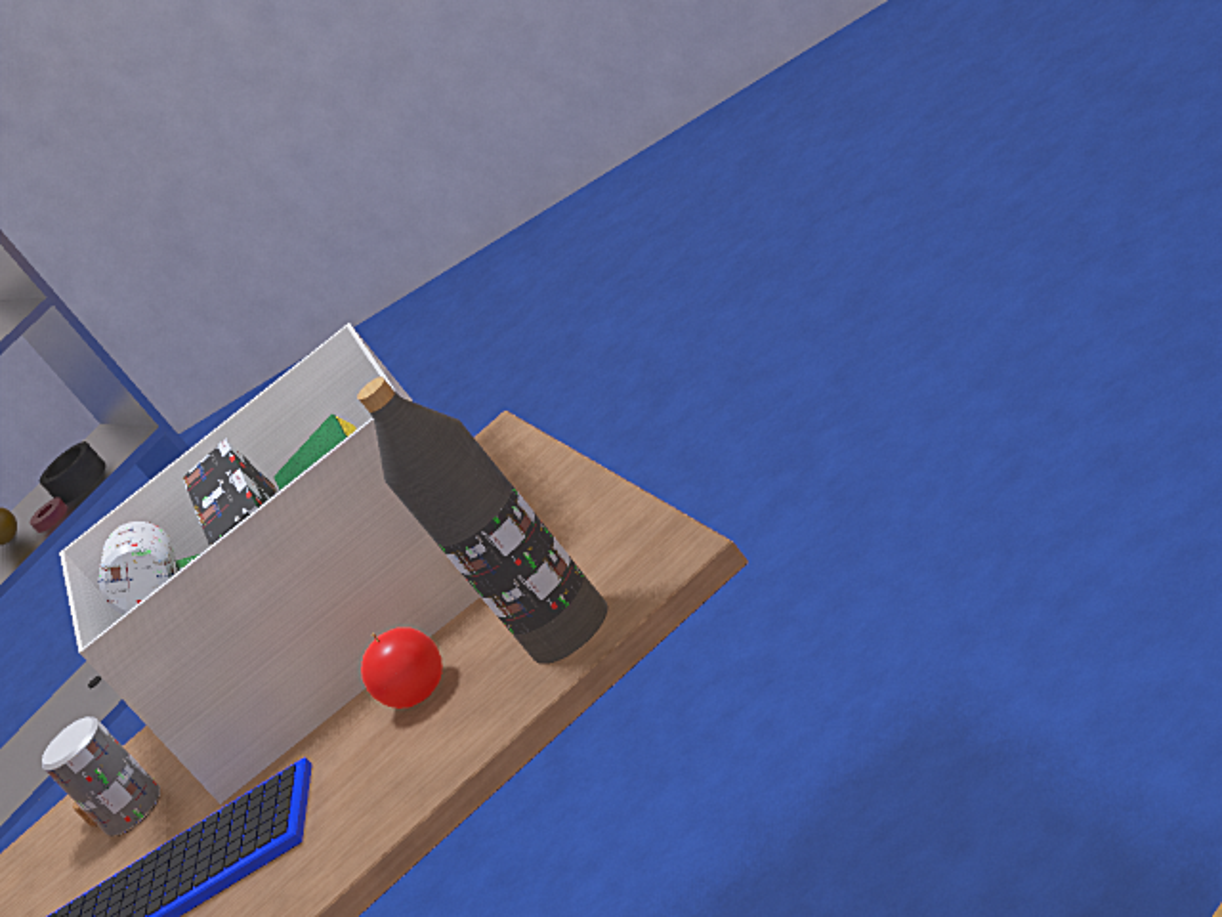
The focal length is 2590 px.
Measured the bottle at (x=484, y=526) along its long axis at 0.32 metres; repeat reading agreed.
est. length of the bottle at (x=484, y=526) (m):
0.32
